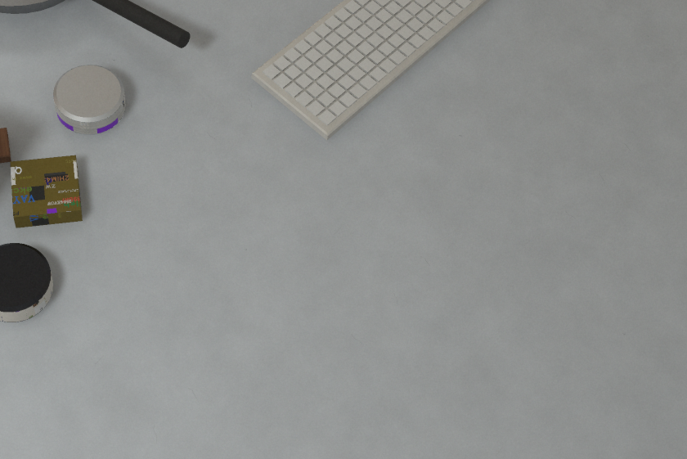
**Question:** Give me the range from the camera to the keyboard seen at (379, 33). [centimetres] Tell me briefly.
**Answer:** Roughly 161 centimeters from the viewpoint.

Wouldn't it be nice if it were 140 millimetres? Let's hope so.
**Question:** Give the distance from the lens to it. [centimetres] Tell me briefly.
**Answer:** It's about 161 centimeters away.

